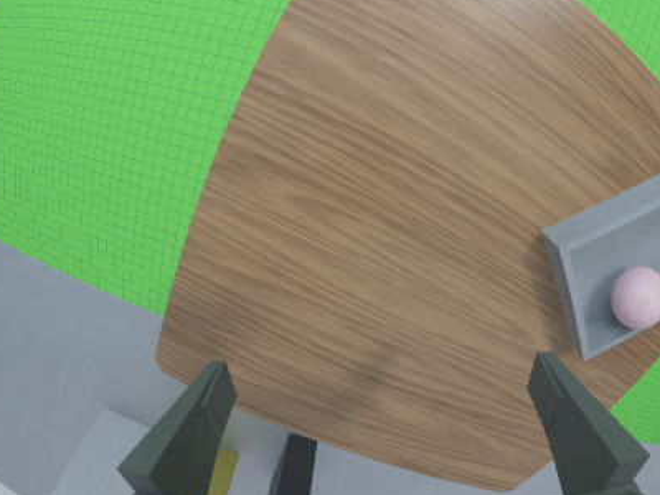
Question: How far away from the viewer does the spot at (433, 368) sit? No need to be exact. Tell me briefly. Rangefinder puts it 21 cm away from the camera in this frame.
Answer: 21 cm from the camera.

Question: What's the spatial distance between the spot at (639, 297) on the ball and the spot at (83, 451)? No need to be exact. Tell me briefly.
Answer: It comes to 155 cm.

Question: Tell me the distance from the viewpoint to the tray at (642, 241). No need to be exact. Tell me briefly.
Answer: It's 16 cm away.

